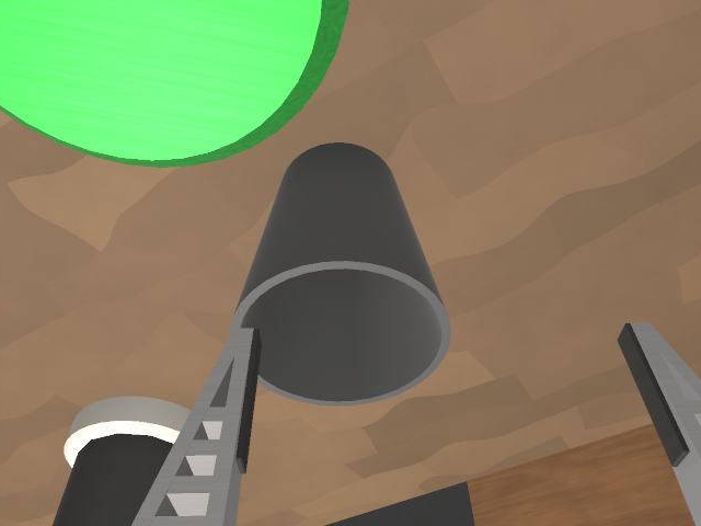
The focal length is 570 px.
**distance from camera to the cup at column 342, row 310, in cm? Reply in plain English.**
23.6 cm or so.

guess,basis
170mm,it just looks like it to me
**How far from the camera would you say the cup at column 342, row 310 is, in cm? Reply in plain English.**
It's 23.6 cm away.

